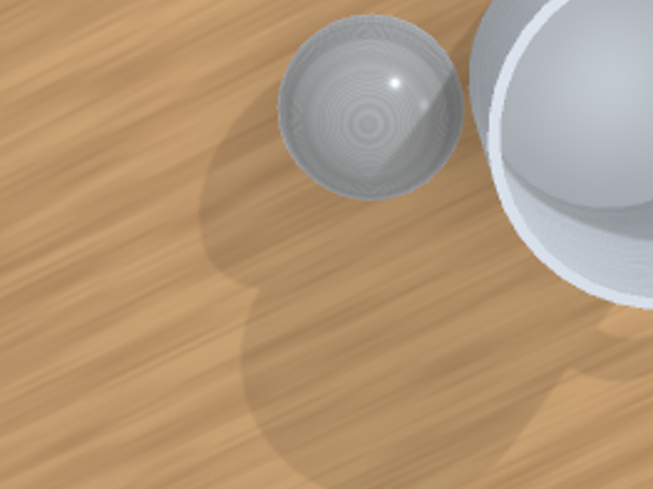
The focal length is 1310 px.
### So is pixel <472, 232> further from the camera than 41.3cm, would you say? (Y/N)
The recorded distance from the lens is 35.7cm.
N

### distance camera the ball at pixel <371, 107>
30.3cm

